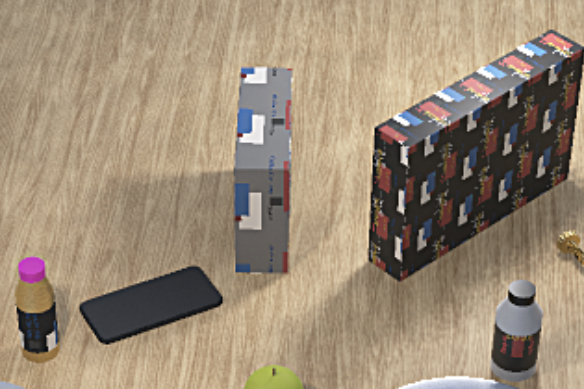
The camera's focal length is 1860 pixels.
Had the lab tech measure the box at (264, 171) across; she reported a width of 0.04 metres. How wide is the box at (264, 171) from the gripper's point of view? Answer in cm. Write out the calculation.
True size ≈ 4.0 cm (from the question)
There's nothing to calculate: the width is 4.0 cm.
